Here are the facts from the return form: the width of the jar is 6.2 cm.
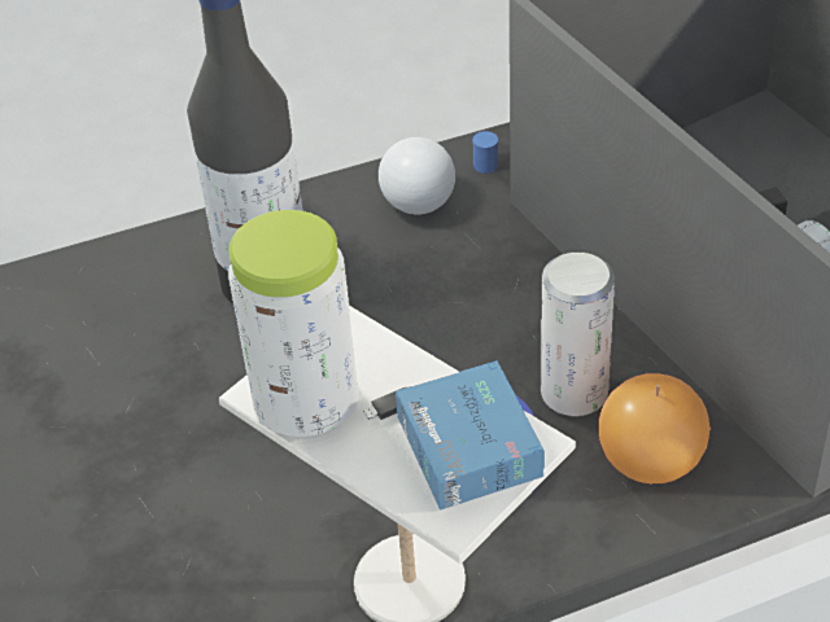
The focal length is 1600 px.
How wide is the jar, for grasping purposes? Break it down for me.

True span ≈ 6.2 cm (your figure)
No estimate is needed, so the answer is 6.2 cm.
